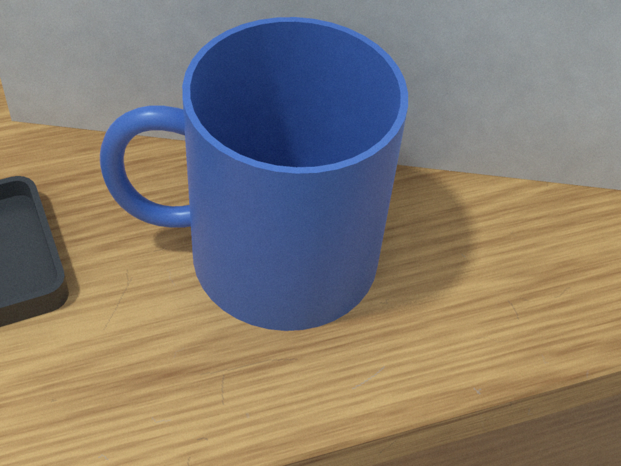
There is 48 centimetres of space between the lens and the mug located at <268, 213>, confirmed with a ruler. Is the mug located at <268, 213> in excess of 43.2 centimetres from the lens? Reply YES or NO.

YES.

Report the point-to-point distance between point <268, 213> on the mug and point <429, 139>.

18.9 centimetres.

